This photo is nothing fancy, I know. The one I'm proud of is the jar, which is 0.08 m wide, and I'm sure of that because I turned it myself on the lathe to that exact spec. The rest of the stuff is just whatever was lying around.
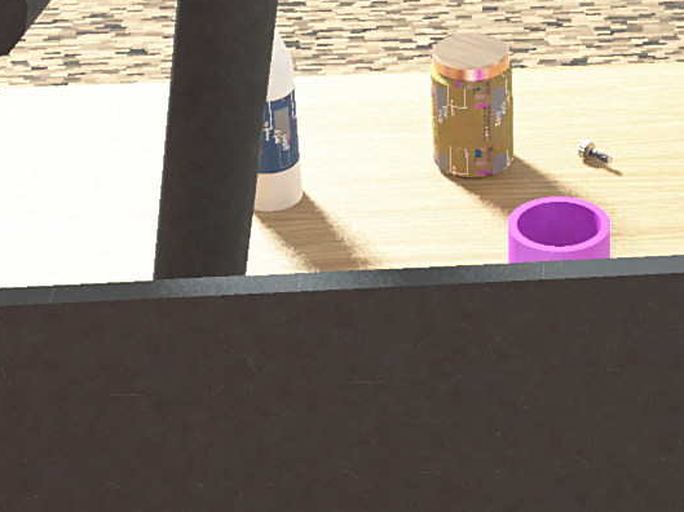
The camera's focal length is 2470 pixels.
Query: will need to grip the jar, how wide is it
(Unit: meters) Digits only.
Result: 0.08
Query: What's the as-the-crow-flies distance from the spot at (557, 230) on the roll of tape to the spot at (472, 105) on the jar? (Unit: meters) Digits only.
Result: 0.16
